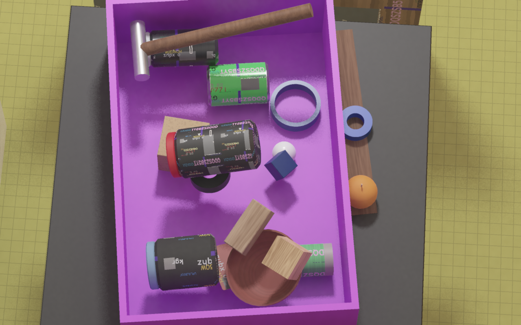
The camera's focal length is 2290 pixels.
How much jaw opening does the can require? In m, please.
roughly 0.07 metres
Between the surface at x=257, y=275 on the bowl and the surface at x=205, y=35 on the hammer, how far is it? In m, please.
roughly 0.43 metres
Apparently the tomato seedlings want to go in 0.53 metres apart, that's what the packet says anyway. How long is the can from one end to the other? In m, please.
roughly 0.11 metres
